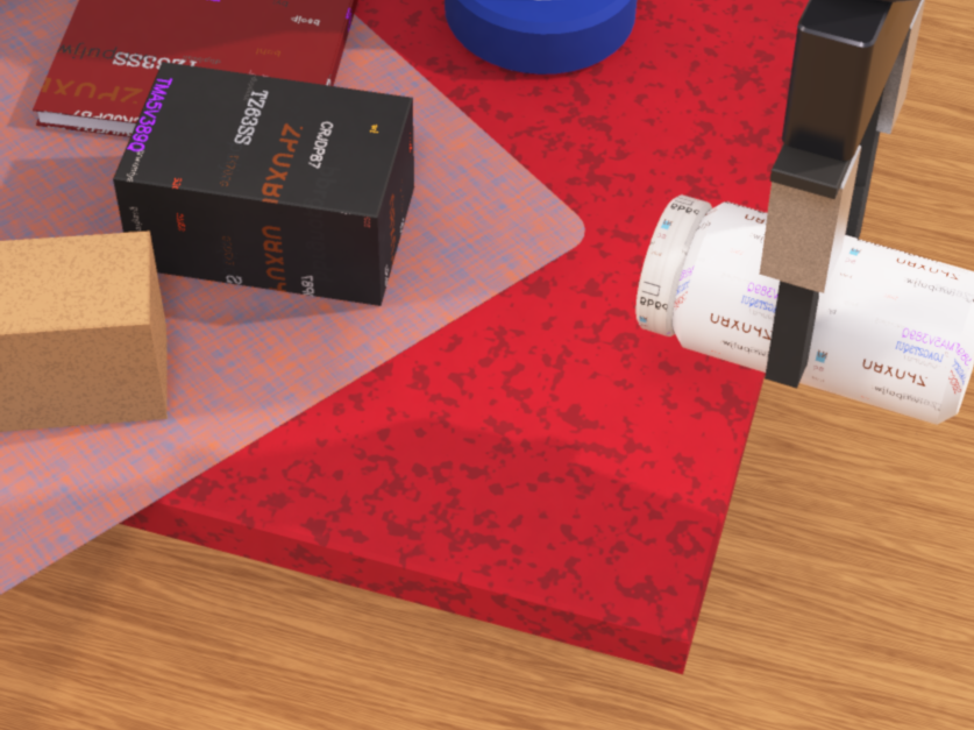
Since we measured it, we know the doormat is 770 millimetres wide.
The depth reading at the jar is 728 millimetres.
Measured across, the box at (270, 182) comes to 132 millimetres.
